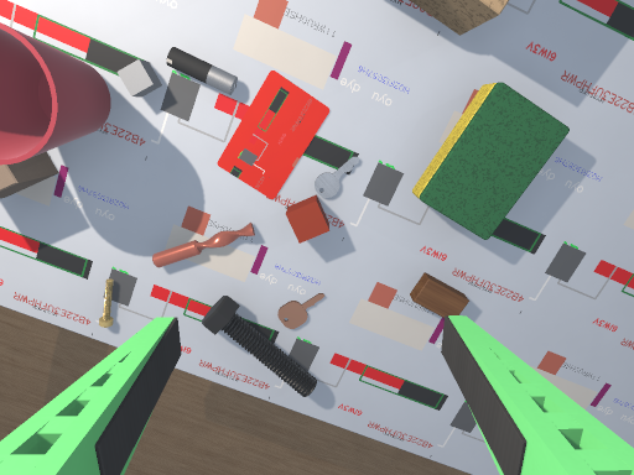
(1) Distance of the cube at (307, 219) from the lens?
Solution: ~33 cm
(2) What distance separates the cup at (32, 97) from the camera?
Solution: ~32 cm
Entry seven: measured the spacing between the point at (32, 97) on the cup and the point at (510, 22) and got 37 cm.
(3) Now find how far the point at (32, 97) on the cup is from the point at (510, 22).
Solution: 37 cm
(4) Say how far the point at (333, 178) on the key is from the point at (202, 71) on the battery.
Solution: ~13 cm
